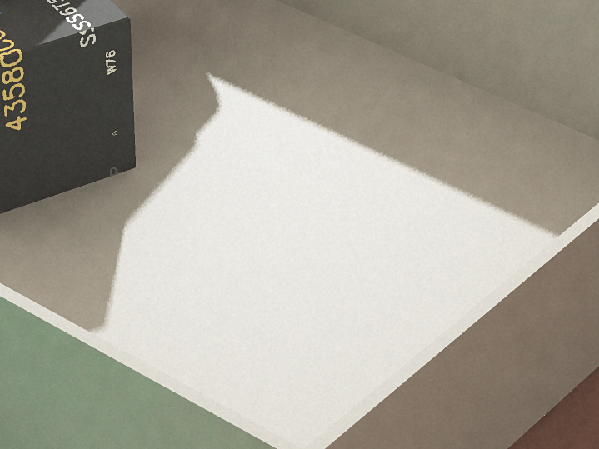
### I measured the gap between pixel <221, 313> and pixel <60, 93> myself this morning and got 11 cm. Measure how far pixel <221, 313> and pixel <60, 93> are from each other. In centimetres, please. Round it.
11 cm.

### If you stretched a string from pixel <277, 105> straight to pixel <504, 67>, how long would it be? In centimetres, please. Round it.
~10 cm.

